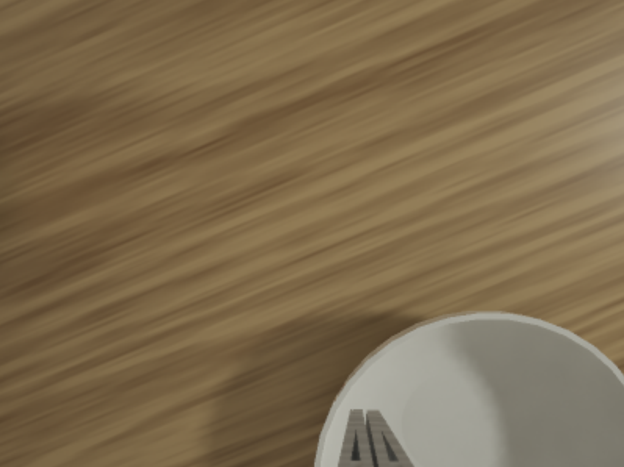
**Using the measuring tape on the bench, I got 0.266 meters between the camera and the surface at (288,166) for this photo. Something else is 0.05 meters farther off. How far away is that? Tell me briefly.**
That would be 0.316 meters.

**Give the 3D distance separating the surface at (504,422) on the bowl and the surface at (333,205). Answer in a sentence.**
As the crow flies, the surface at (504,422) on the bowl to the surface at (333,205) is 0.176 meters.

